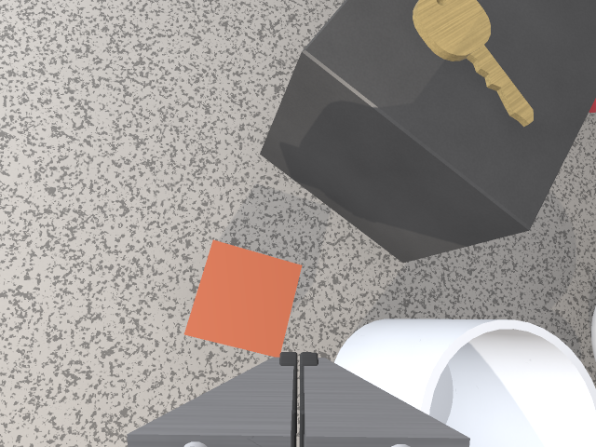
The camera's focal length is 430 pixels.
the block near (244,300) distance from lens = 171 millimetres
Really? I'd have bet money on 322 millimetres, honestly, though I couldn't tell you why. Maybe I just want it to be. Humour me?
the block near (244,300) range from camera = 171 millimetres
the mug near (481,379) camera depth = 198 millimetres
